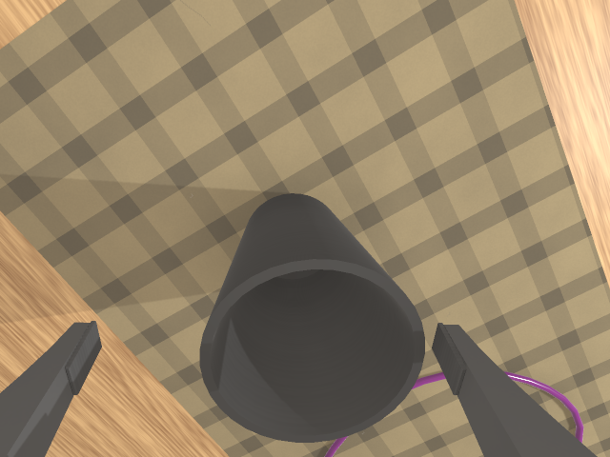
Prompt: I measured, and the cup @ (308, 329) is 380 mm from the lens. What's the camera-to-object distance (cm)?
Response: 38

